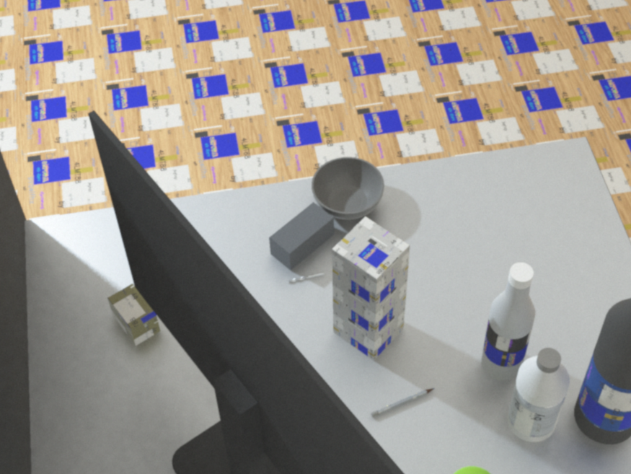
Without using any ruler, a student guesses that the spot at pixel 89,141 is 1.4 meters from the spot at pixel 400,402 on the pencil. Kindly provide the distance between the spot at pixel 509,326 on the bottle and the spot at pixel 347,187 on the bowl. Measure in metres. 0.4 meters
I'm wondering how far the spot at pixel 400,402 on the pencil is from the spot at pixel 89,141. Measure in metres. 1.6 meters
